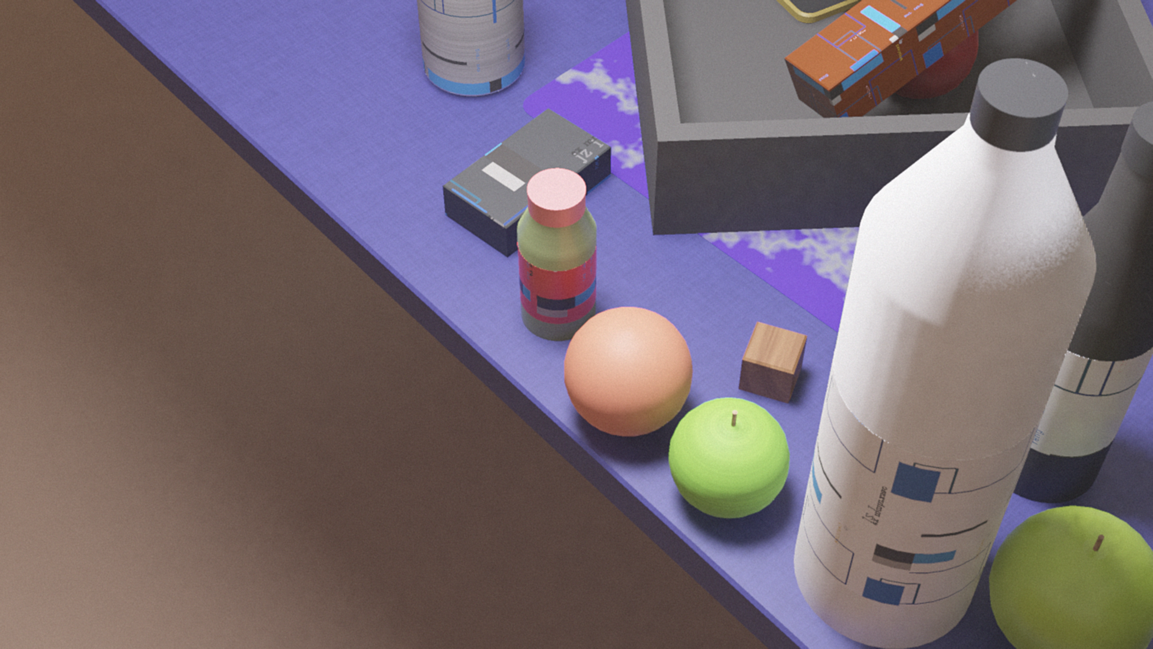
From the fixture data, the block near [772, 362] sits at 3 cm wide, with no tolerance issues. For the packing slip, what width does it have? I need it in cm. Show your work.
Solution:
Real span = 3.0 cm (your figure)
There's nothing to calculate: the width is 3.0 cm.
